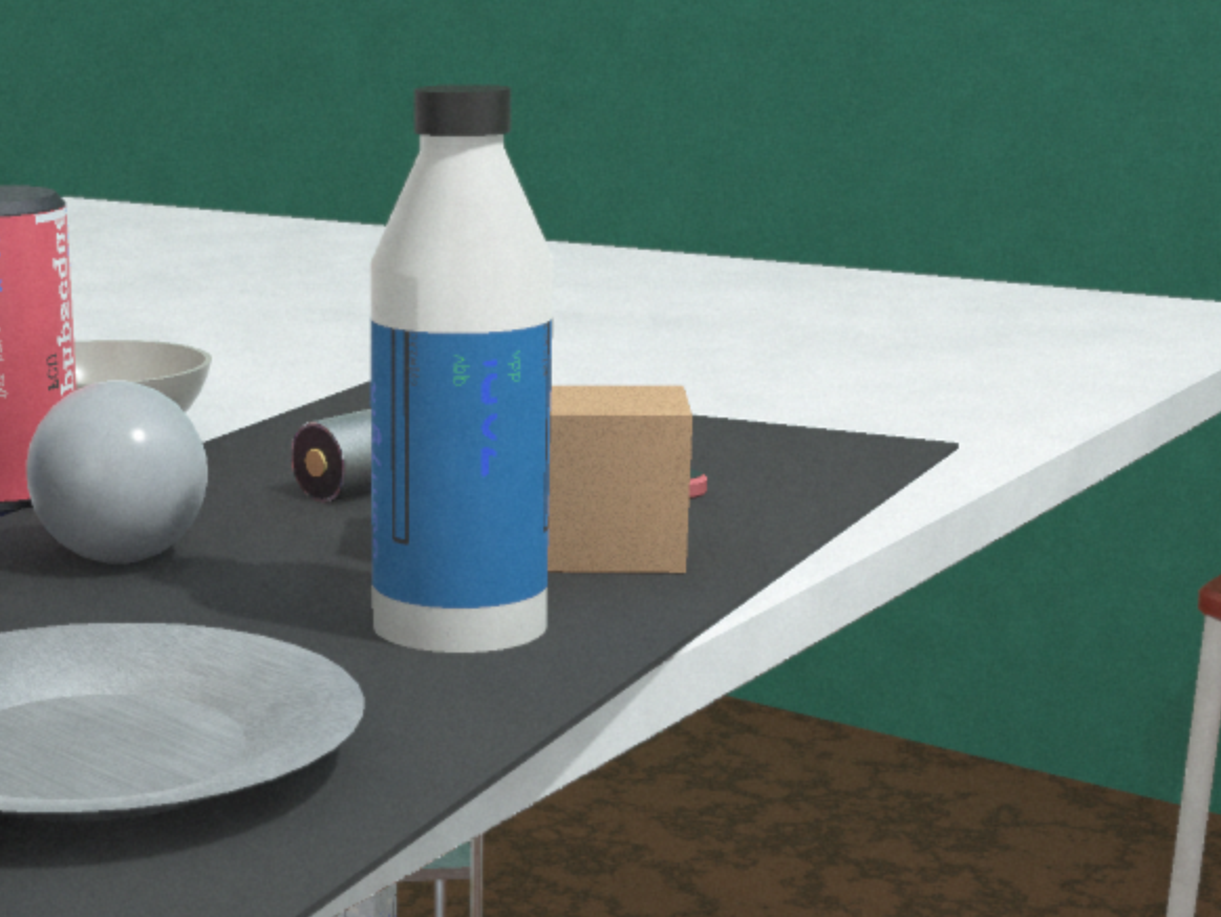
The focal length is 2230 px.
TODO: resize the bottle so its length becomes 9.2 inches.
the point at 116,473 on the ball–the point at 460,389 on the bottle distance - 5.9 inches
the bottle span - 7 inches
